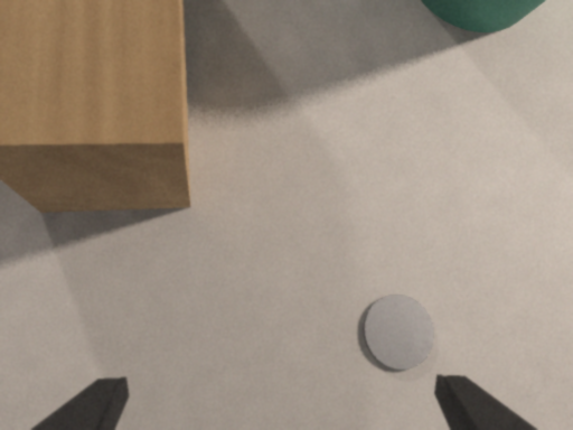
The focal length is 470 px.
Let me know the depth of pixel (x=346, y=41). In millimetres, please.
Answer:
About 192 mm.
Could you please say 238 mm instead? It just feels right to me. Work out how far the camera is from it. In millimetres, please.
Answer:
About 192 mm.
